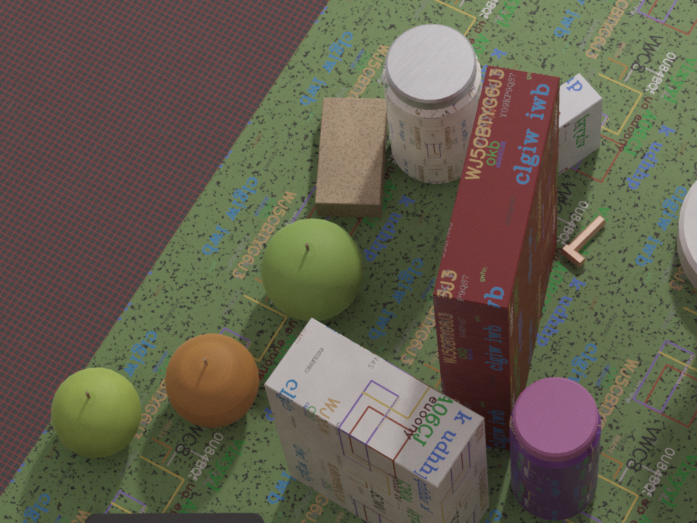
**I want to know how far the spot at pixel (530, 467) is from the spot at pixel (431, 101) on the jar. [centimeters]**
31 centimetres

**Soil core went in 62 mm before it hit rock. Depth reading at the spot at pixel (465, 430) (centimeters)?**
161 centimetres

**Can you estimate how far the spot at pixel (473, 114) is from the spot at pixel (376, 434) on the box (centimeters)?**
34 centimetres

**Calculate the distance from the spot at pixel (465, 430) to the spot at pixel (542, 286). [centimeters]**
24 centimetres

